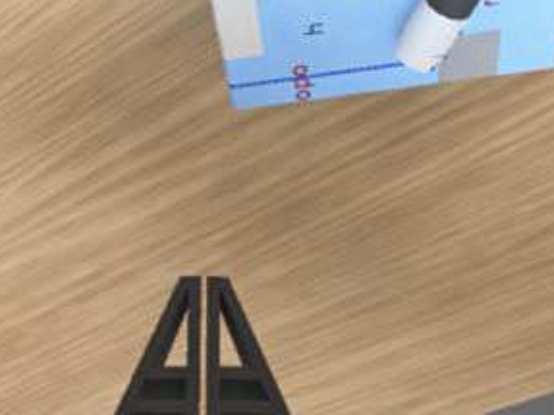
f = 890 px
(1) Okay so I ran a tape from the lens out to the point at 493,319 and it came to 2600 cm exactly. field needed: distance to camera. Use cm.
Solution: 2600 cm can't be right. It looks like about 34.6 cm.
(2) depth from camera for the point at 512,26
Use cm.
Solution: Approximately 19.9 cm.
